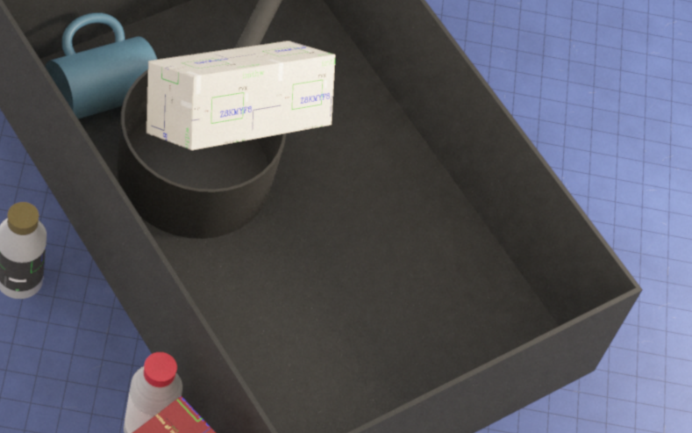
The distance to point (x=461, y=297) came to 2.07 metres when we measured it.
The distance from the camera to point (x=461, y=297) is 2.07 metres.
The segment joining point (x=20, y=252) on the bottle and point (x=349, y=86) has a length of 0.46 metres.
